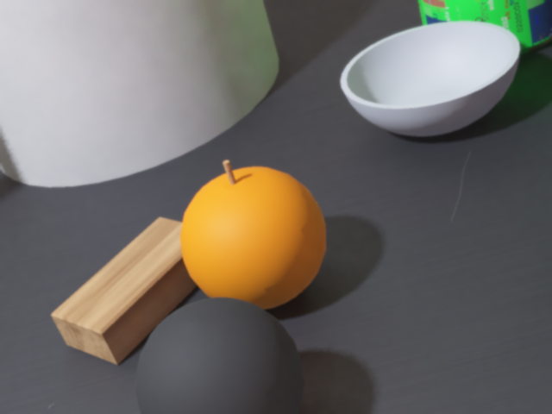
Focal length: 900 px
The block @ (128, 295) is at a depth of 14.8 in.
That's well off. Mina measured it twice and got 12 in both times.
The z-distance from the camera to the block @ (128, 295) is 12 in.
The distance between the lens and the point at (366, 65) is 15.3 in.
